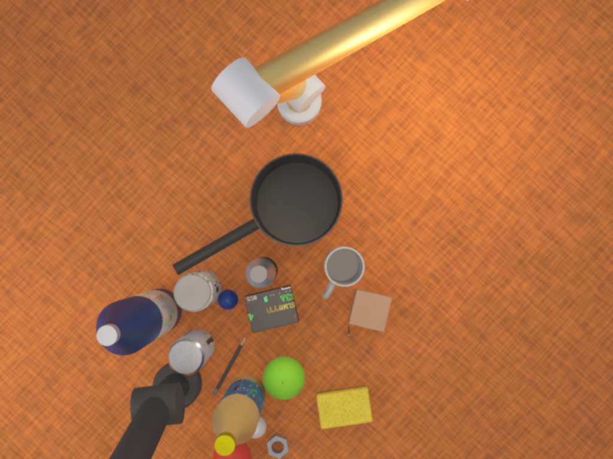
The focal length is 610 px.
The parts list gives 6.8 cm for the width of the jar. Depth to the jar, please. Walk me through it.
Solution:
Physical span ≈ 6.8 cm (your figure)
Edges: (191, 272), (203, 308)
Apparent span = √((203 - 191)² + (308 - 272)²) = 38 px
Distance from the camera = focal length × physical span / apparent span = 610 × 6.8 / 38 = 109.2 cm
